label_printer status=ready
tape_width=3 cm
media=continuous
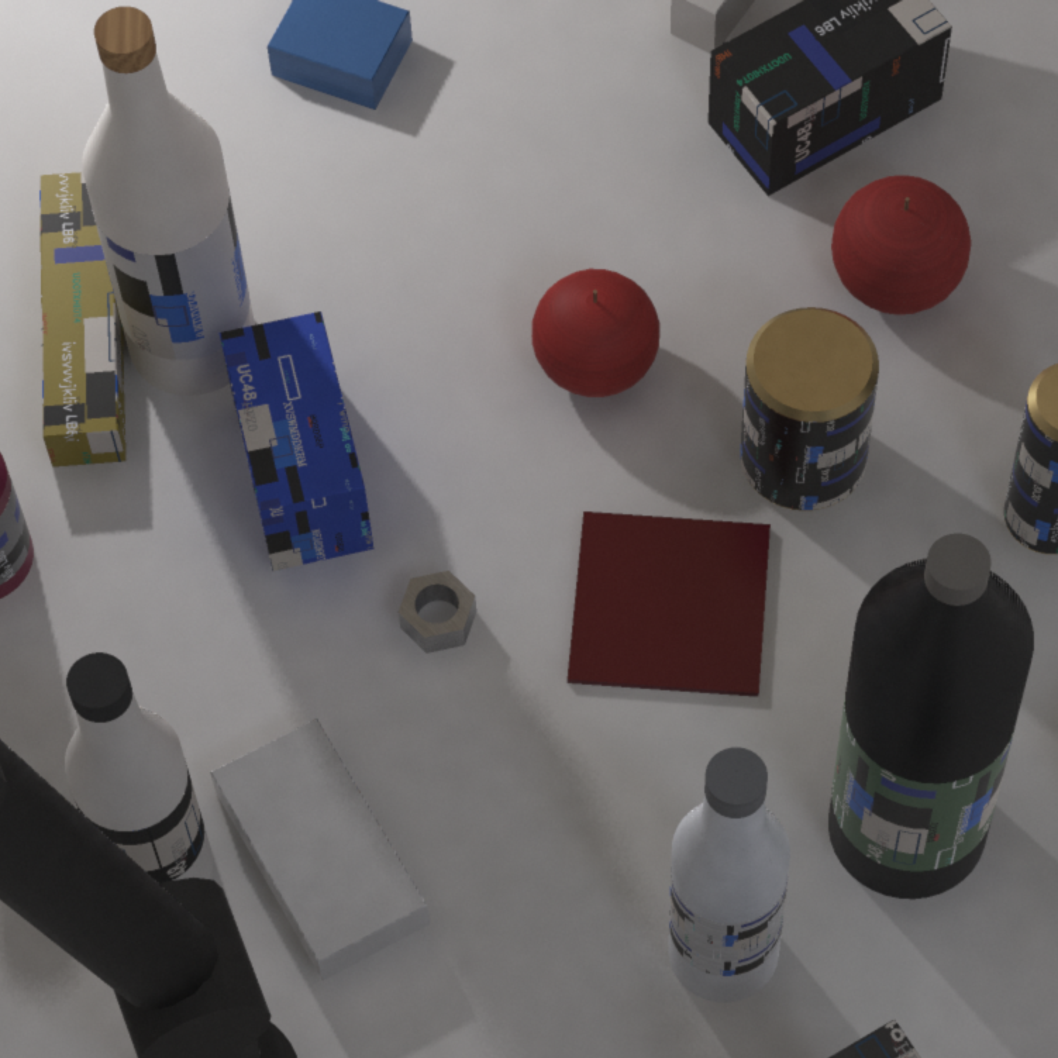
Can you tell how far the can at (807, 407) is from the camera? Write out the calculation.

True size ≈ 7.1 cm
Edges: (745, 401), (872, 417)
Apparent size = sqrt((872 - 745)^2 + (417 - 401)^2) = 128 px
Focal length ≈ 3260 px
Depth = focal length * true size / apparent size = 3260 * 7.1 / 128 = 180.8 cm
